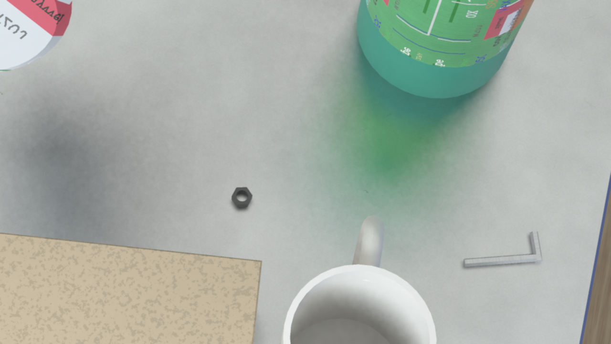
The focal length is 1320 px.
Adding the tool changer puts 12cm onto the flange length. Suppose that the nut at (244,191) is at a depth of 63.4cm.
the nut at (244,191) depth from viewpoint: 63.4cm
